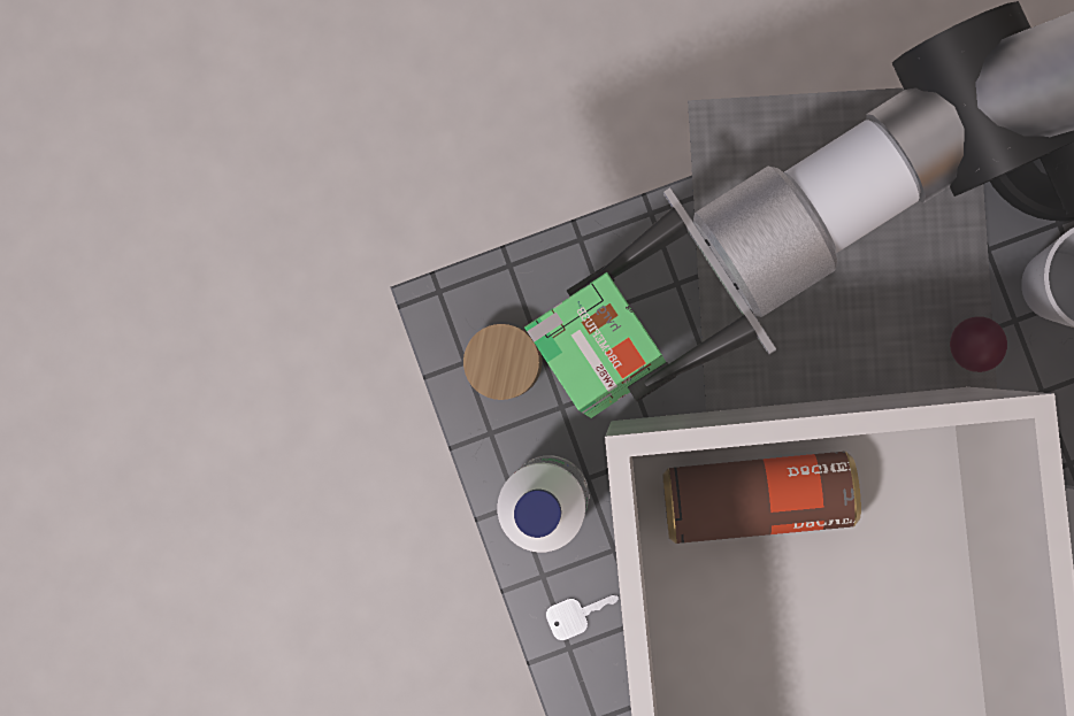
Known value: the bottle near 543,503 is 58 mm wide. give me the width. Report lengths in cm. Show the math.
True size: about 5.8 cm (your figure)
So the width is 5.8 cm.
